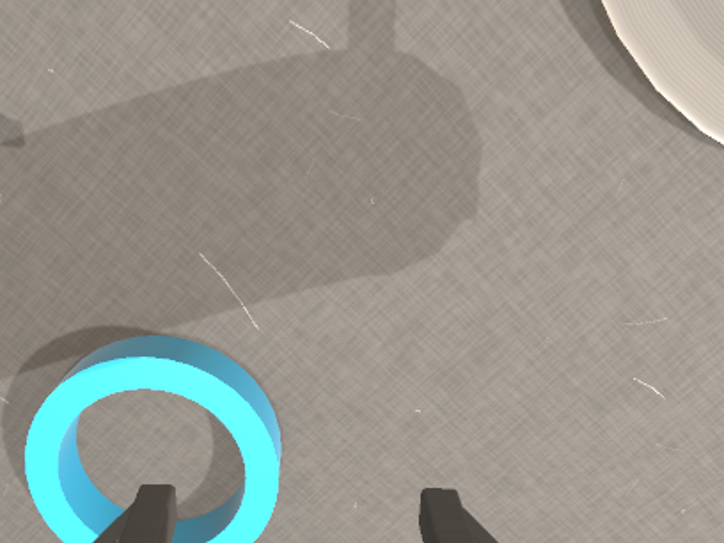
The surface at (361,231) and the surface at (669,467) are 17 cm apart.
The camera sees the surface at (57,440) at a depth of 27 cm.
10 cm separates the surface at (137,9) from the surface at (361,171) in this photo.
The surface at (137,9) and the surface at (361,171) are 10 cm apart.
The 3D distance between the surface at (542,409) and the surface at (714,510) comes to 10 cm.
